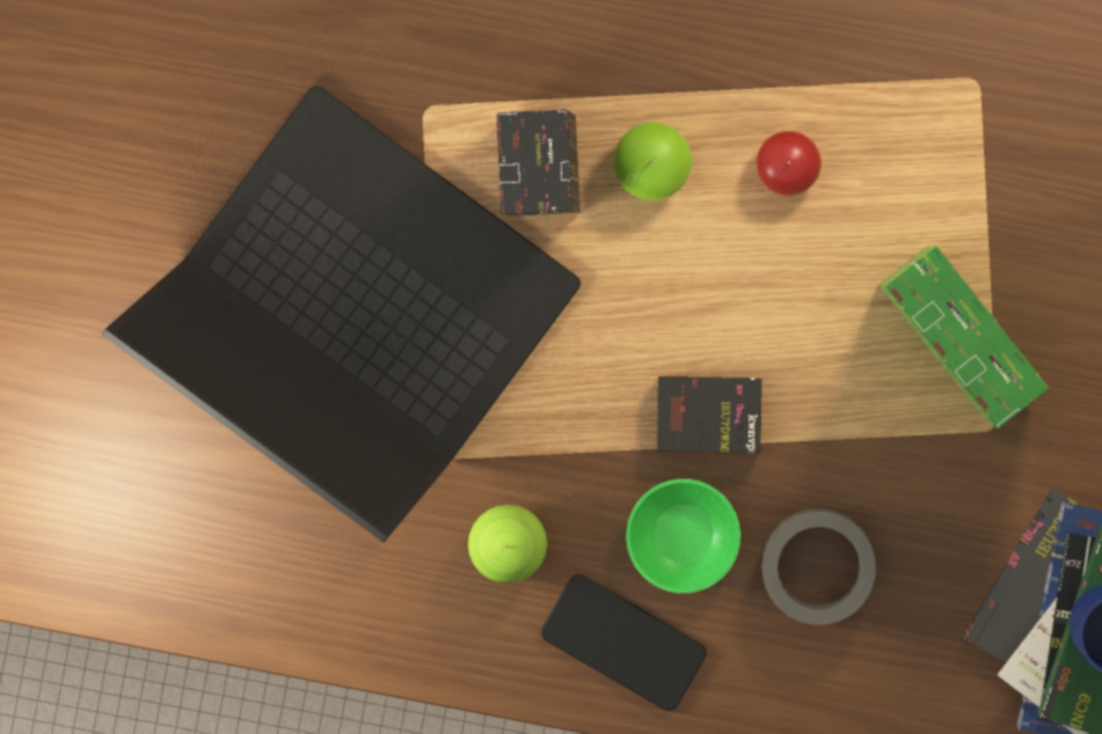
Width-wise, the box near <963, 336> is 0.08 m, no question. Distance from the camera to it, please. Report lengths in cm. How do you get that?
Real span ≈ 8.0 cm (as stated)
Endpoints: (936, 358), (991, 315)
Span in pixels = √((991 − 936)² + (358 − 315)²) = 70 px
Focal length ≈ 4080 px
Depth = focal length × real span / span in pixels = 4080 × 8.0 / 70 = 466.3 cm
